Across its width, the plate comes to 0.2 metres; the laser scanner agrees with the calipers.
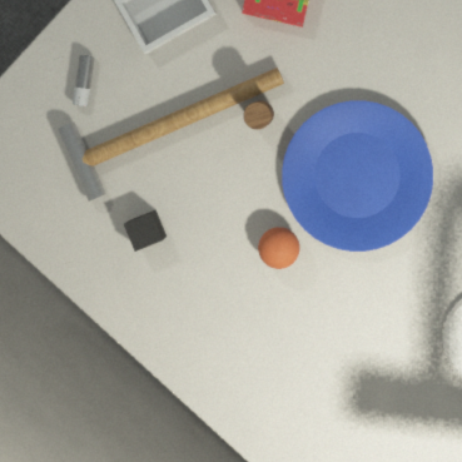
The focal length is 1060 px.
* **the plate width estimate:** 0.2 metres
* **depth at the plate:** 1.43 metres
